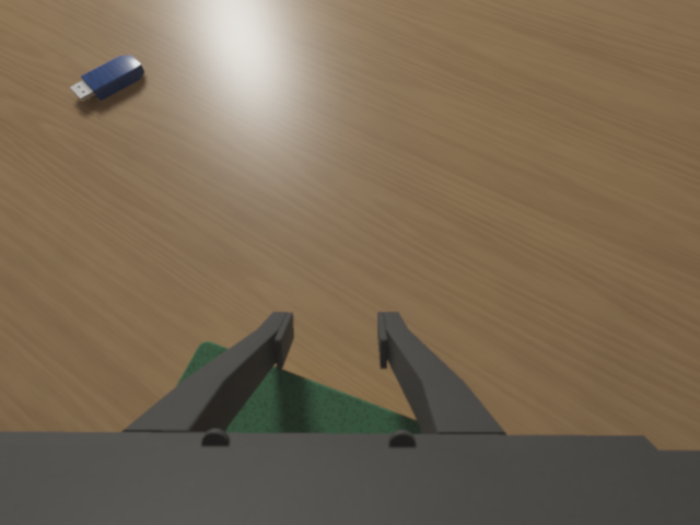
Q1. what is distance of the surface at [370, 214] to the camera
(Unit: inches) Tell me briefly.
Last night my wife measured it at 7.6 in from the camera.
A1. Using the given value, 7.6 in.

